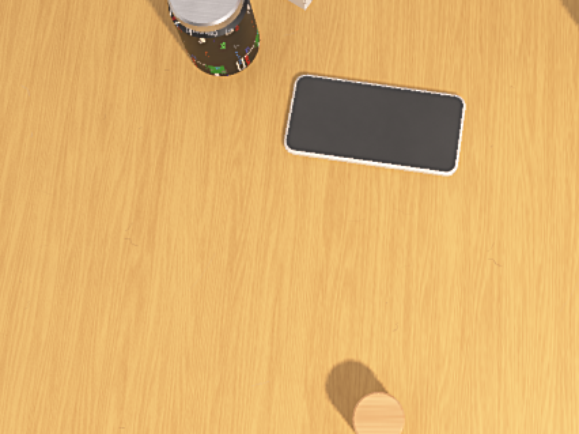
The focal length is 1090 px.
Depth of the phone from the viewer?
0.95 m
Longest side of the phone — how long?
0.151 m
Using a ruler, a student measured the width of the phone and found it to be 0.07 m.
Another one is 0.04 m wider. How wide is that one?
0.11 m
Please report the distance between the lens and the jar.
0.83 m
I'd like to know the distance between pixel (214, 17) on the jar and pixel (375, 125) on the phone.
0.167 m
